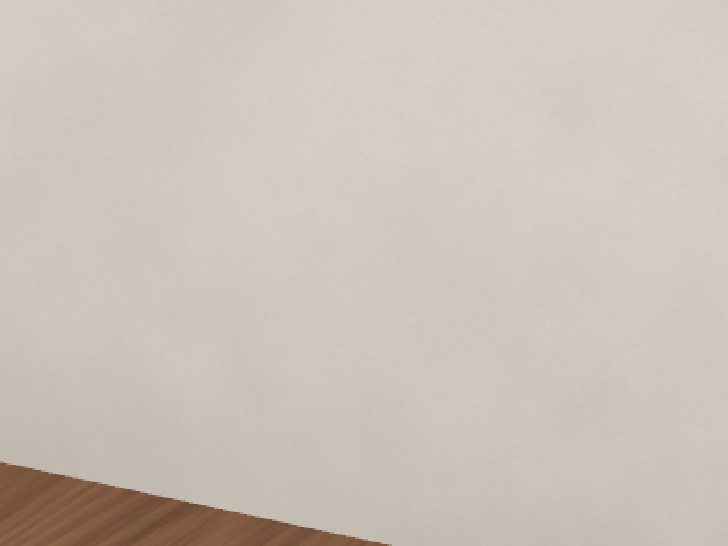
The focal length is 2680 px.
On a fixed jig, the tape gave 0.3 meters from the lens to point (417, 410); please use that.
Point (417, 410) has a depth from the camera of 0.3 meters.
